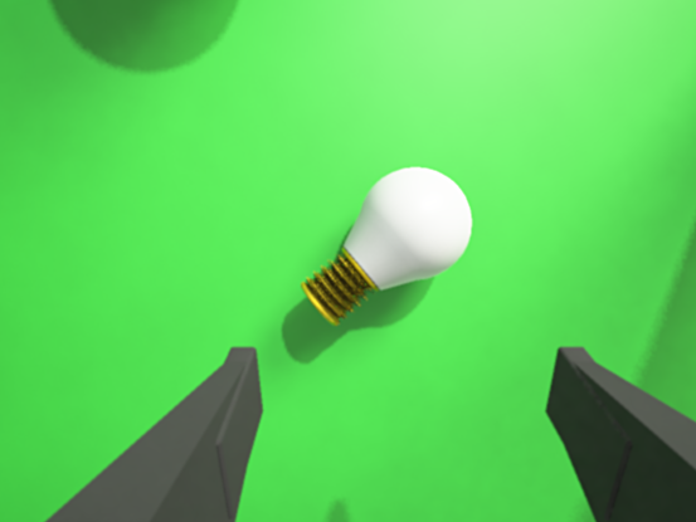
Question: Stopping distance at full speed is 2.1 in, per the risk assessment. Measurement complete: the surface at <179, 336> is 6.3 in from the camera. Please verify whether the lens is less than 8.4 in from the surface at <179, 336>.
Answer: yes

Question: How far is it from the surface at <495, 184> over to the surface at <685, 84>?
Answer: 3.3 in

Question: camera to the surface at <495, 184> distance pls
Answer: 6.3 in

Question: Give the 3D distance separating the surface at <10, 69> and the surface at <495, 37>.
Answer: 6.9 in

